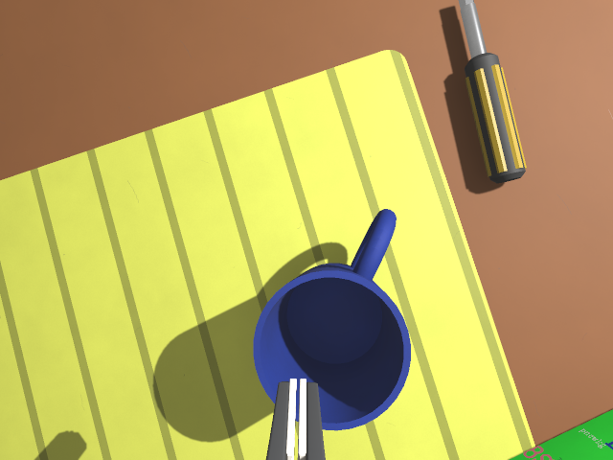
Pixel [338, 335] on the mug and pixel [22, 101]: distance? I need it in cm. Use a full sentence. From pixel [338, 335] on the mug to pixel [22, 101] it is 28.1 centimetres.
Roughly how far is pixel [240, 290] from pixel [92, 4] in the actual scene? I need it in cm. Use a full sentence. A string stretched from pixel [240, 290] to pixel [92, 4] would measure 23.3 centimetres.
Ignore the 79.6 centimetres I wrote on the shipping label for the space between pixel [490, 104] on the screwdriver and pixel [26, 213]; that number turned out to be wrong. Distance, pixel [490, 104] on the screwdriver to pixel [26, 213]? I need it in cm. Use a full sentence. A straight line from pixel [490, 104] on the screwdriver to pixel [26, 213] would be 32 centimetres long.
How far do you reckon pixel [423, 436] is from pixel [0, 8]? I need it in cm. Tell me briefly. Between pixel [423, 436] and pixel [0, 8], the distance is 42.4 centimetres.
